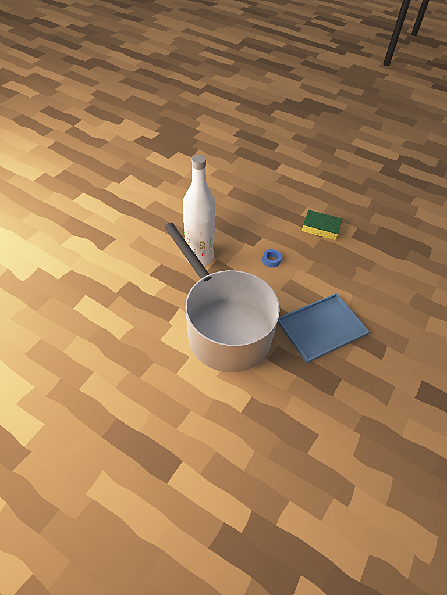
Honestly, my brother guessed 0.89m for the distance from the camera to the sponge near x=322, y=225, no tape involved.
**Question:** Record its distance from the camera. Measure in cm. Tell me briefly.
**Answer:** 123.2 centimeters, roughly.

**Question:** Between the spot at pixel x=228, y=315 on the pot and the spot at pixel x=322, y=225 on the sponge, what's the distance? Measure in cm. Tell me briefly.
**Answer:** About 39.5 centimeters.

